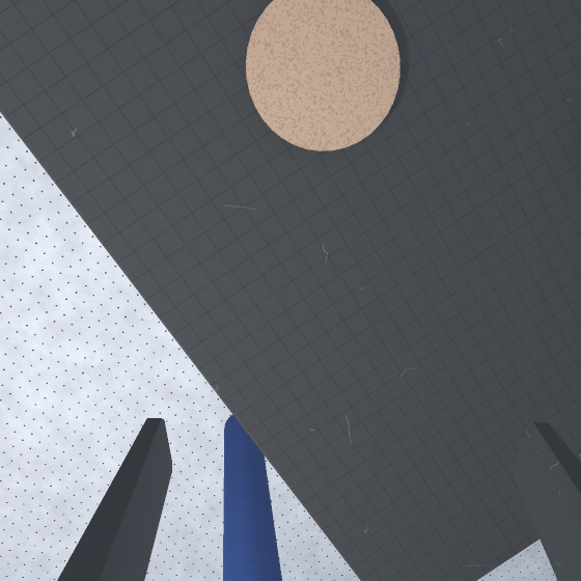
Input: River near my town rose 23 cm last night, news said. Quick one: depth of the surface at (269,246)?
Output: 30.6 cm.
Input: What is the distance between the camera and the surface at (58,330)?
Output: 105.8 cm.
